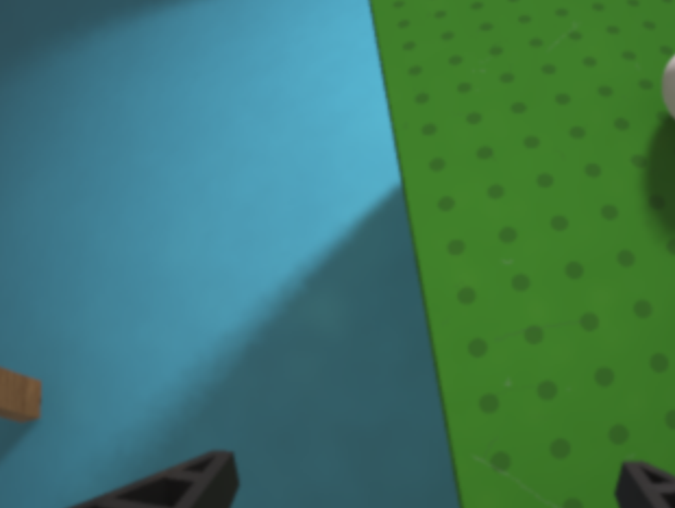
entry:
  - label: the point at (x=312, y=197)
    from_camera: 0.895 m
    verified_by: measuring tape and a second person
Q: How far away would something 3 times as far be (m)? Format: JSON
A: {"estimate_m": 2.685}
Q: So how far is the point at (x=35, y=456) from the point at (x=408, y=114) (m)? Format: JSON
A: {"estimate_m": 1.065}
